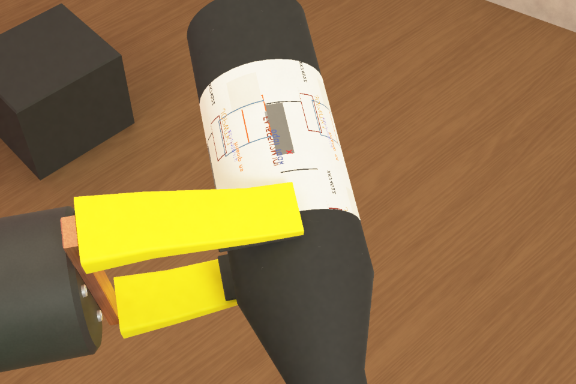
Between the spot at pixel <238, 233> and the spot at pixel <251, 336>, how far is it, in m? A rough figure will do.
~1.35 meters.
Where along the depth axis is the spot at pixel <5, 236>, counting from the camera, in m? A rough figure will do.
~0.32 meters.
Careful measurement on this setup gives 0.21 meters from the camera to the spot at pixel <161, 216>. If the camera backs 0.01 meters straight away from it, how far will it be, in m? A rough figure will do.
0.22 meters.
